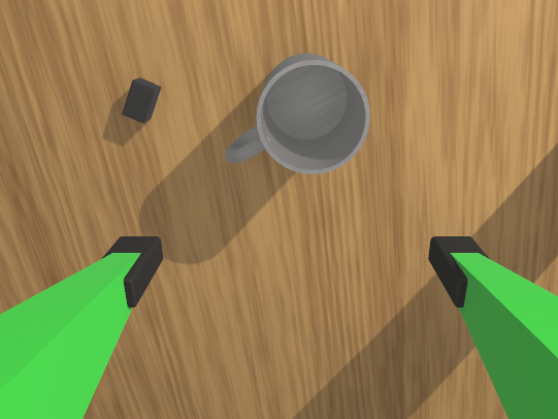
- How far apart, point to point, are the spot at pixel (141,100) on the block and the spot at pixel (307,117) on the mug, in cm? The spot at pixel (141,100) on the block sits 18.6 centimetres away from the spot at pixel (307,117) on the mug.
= 18.6
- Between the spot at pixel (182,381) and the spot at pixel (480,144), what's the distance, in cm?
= 53.4
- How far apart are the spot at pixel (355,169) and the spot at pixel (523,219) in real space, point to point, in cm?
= 23.5
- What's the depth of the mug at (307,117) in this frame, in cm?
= 52.1
